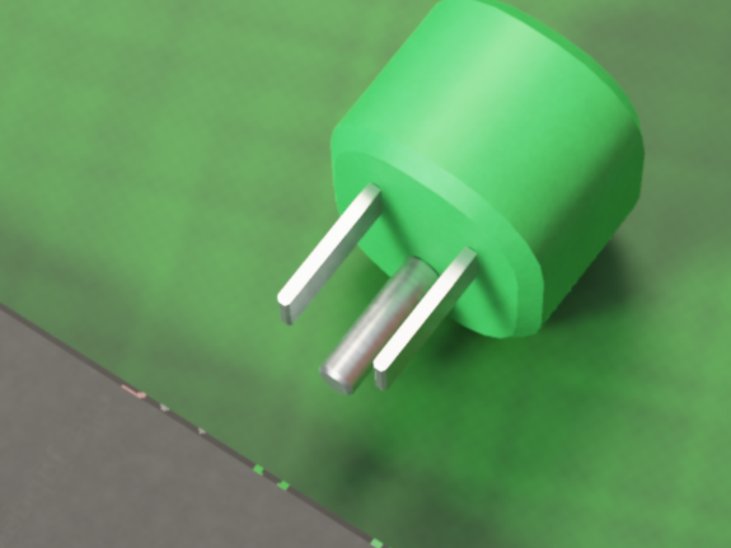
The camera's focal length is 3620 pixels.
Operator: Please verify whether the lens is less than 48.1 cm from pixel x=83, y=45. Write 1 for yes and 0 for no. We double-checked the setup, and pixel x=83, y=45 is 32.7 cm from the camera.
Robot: 1
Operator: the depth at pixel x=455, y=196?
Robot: 29.1 cm.
